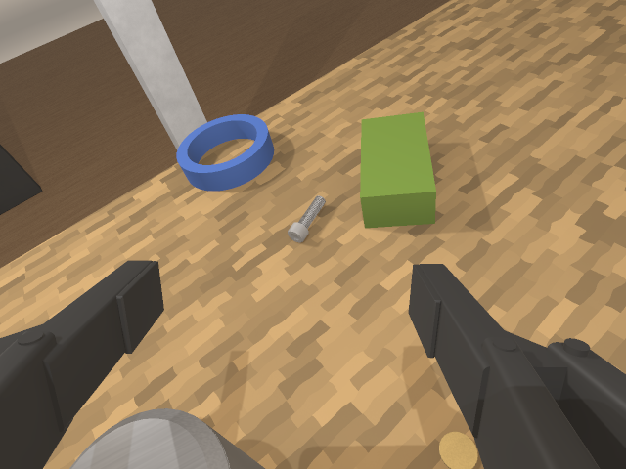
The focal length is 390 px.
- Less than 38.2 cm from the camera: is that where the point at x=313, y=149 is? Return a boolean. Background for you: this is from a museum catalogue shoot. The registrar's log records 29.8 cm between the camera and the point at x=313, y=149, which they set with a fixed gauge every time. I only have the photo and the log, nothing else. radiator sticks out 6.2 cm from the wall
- true
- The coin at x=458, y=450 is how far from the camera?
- 15 cm
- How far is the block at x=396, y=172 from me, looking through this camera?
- 22.5 cm
